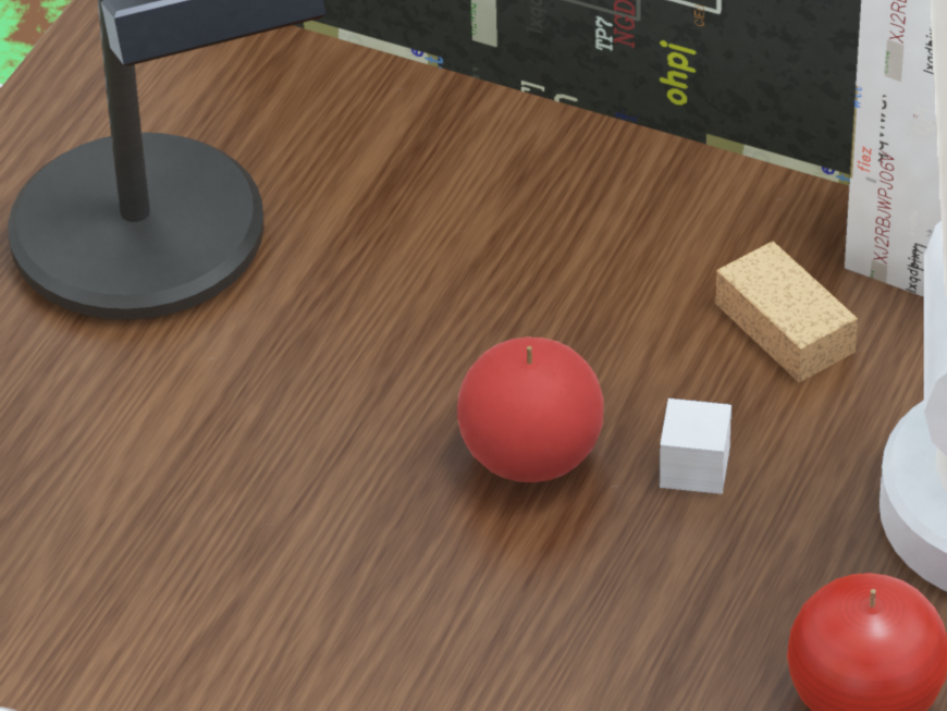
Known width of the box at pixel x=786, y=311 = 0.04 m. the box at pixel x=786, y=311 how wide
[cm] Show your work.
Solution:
Actual span: about 4.0 cm, as given
No estimate is needed, so the answer is 4.0 cm.
